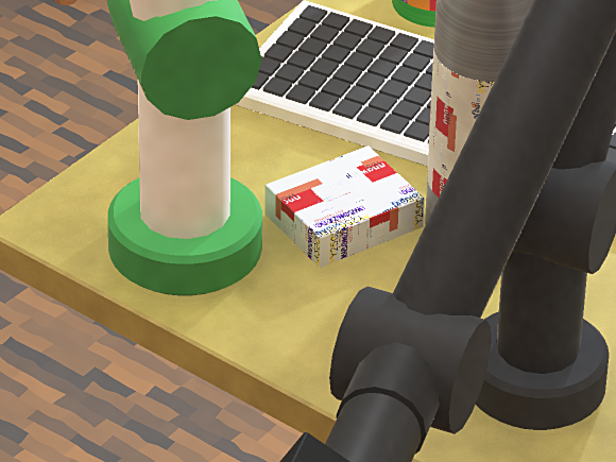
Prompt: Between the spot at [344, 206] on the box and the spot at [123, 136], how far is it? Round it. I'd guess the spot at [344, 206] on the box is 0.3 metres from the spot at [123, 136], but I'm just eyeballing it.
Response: 0.2 metres

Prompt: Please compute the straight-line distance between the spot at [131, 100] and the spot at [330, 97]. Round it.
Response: 1.4 metres

